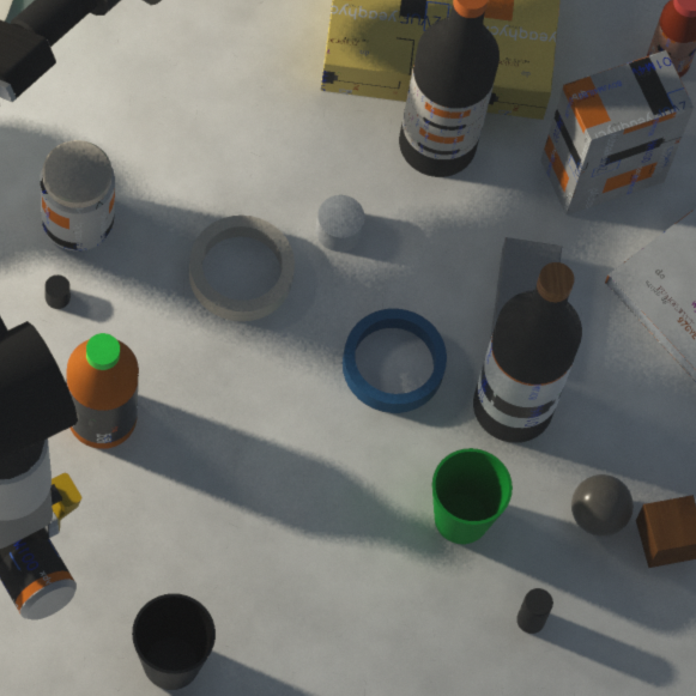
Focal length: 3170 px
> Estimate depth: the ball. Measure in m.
2.87 m.
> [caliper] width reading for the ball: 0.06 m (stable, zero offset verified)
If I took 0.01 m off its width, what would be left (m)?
0.05 m.
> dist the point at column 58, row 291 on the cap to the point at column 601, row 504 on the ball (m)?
0.59 m.
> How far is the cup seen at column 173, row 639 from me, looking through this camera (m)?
3.12 m.
